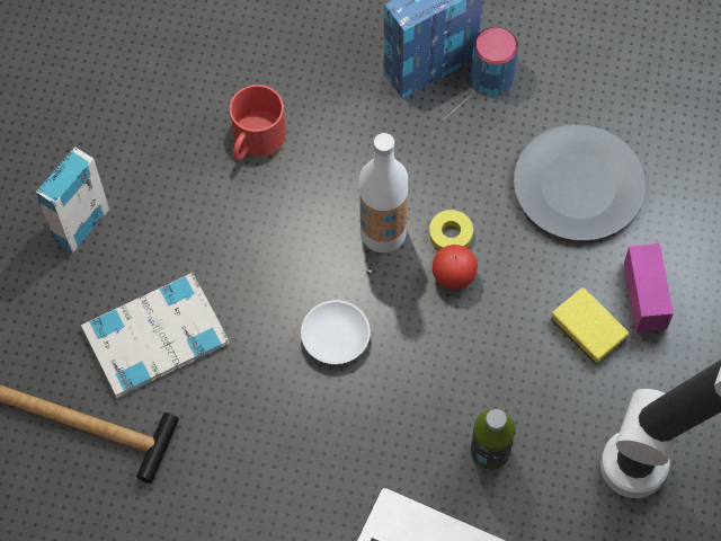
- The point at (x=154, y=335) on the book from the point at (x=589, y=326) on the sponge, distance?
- around 0.7 meters
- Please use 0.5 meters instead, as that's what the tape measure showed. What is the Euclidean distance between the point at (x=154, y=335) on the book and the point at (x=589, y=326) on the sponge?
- 0.5 meters
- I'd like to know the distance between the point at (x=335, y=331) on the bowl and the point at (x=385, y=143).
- around 0.26 meters
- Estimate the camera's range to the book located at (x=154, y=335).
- around 1.94 meters
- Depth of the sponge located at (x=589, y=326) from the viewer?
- around 1.94 meters
